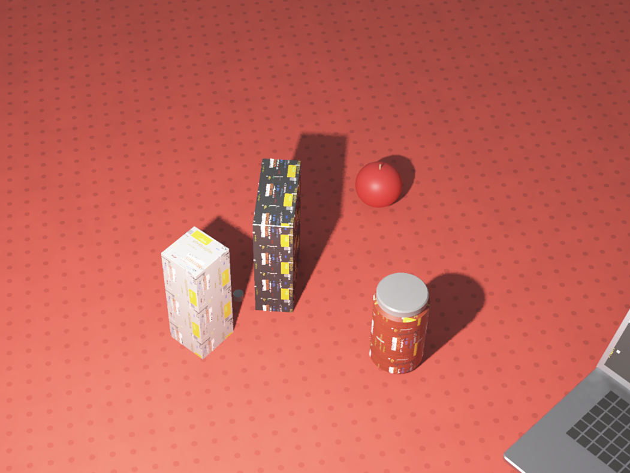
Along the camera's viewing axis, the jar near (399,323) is 1.74 m out.
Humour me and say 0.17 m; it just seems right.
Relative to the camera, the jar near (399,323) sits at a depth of 1.74 m.
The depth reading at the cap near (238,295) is 1.92 m.
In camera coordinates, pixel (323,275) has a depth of 1.97 m.
